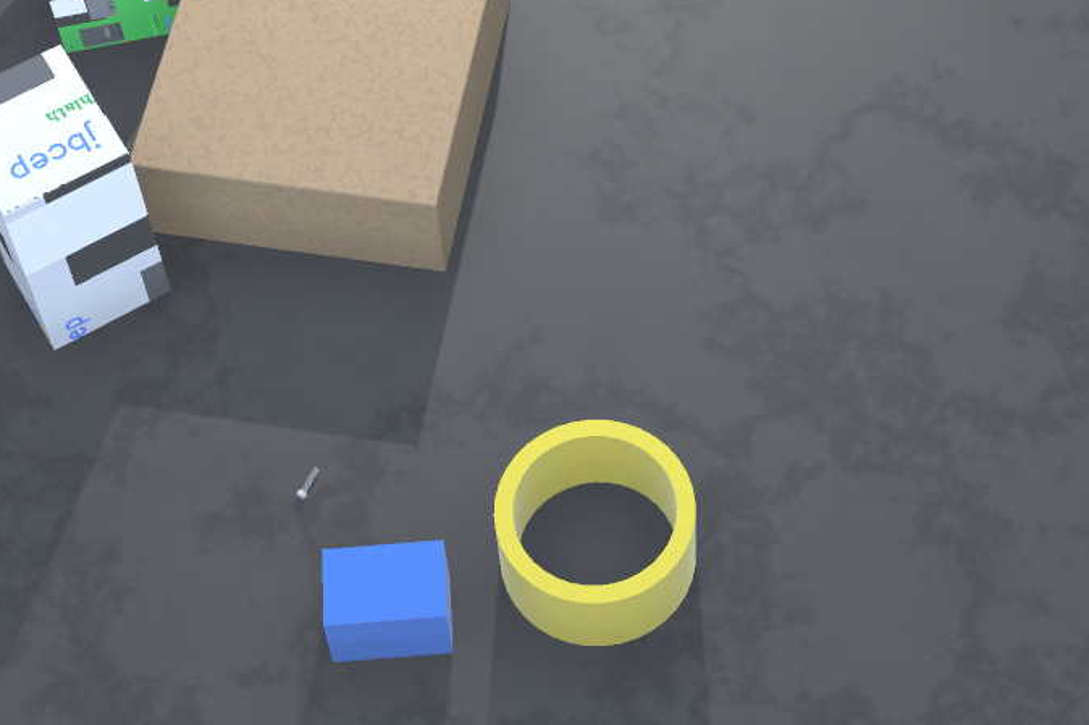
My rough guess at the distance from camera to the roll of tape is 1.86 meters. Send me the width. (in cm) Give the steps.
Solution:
Distance from the camera ≈ 129.8 cm
Opposite edges: (496, 532), (695, 532)
Size in the image = 695 - 496 = 199 px
Focal length ≈ 2820 px
True size = distance from the camera * size in the image / focal length = 129.8 * 199 / 2820 = 9.2 cm
